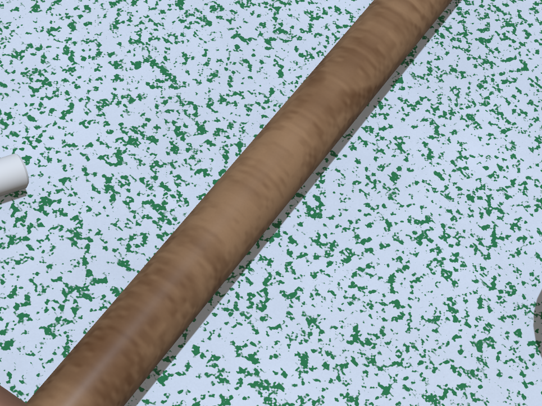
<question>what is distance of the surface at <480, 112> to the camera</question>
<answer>about 22.9 in</answer>
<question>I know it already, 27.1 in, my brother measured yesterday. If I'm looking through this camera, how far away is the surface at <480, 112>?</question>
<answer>27.1 in</answer>
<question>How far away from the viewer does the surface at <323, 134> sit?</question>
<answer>about 24.8 in</answer>
